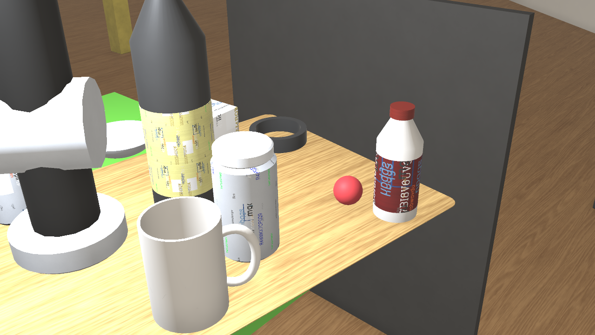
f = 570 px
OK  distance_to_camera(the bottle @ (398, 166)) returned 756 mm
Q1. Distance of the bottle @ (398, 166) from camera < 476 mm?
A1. no

